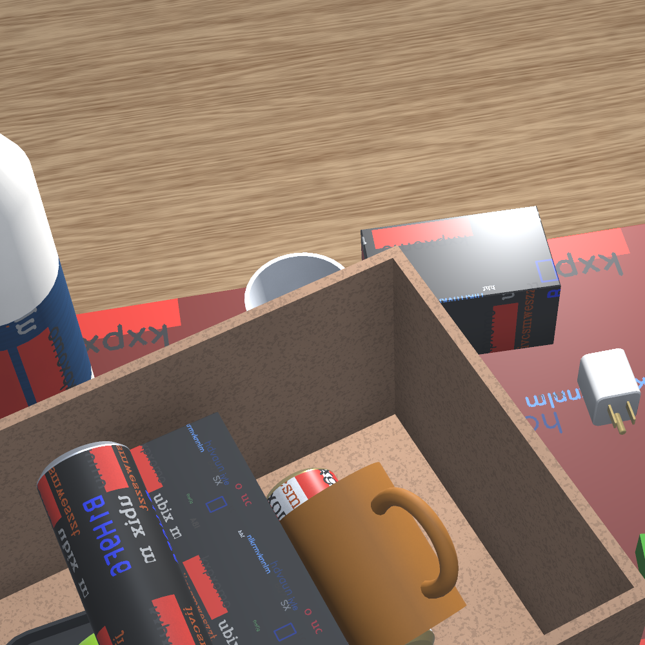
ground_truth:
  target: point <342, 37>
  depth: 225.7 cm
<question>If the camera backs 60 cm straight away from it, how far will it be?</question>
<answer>285.7 cm</answer>
